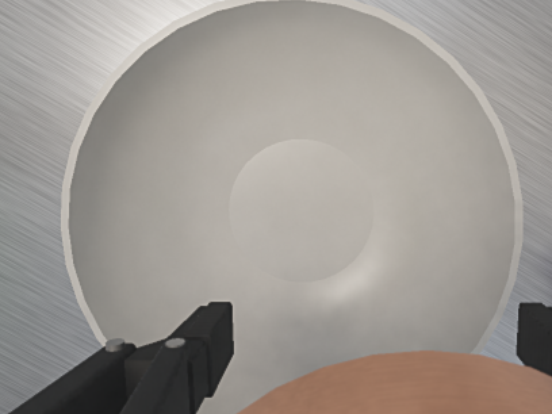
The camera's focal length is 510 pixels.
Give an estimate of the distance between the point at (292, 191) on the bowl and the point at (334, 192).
~2.1 cm
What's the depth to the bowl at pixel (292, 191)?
~25.2 cm
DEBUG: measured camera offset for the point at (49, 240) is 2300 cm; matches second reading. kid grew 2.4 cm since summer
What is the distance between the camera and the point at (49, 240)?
About 27.4 cm, going by the photo. Is 2300 cm a typo?
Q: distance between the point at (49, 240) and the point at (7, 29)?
~10.4 cm
